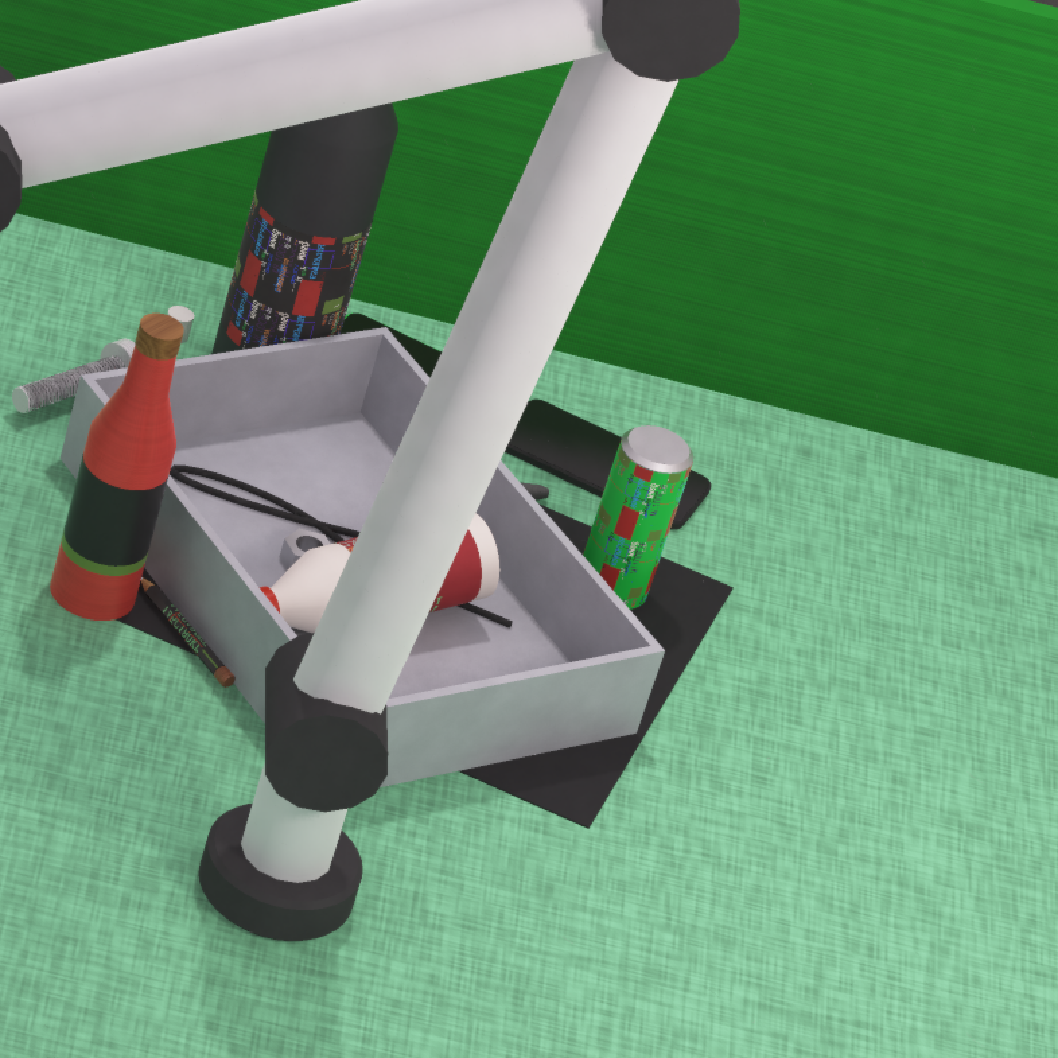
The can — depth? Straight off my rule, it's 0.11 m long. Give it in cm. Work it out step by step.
Real size ≈ 11.0 cm (your figure)
Edge pixels: (610, 585), (664, 429)
Apparent size = √((664 - 610)² + (585 - 429)²) = 165 px
Focal length ≈ 5120 px
Depth = focal length · real size / apparent size = 5120 · 11.0 / 165 = 341.3 cm
